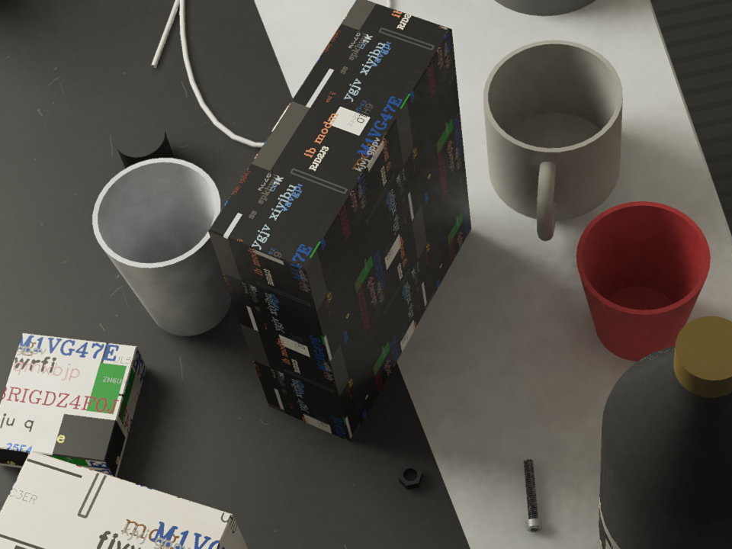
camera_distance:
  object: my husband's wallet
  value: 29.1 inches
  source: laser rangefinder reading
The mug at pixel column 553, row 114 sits 45.2 inches from the camera.
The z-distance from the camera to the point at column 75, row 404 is 41.1 inches.
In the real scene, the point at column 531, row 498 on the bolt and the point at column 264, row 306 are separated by 8 inches, point to point.
